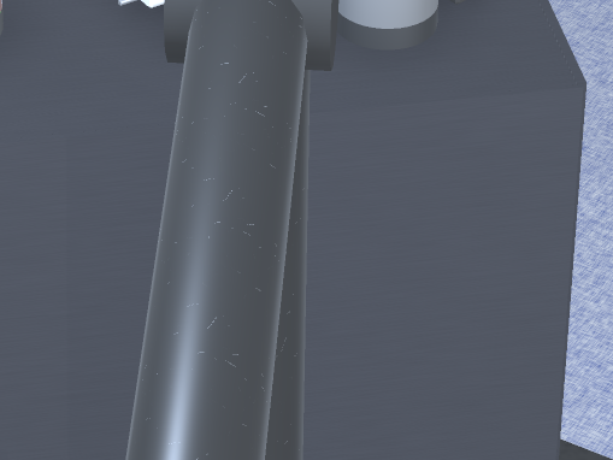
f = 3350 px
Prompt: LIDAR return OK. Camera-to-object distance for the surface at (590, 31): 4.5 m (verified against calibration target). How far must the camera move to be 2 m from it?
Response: 2.5 m

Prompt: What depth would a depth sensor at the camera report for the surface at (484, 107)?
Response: 1.95 m

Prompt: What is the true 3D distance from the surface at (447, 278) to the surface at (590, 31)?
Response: 2.52 m

